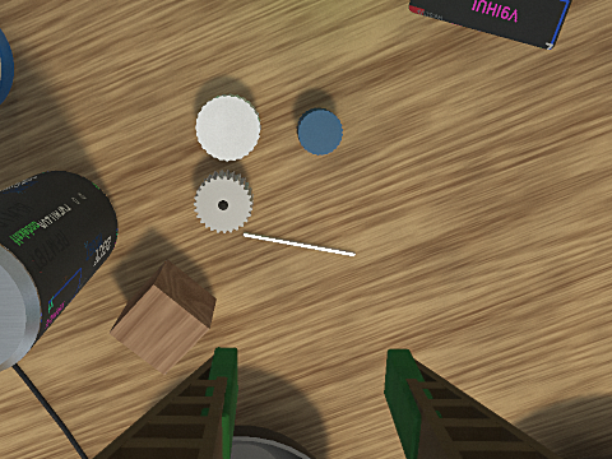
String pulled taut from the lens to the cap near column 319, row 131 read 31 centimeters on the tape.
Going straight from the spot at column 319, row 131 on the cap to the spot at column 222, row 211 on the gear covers 7 centimeters.
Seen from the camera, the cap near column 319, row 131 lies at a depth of 31 centimeters.
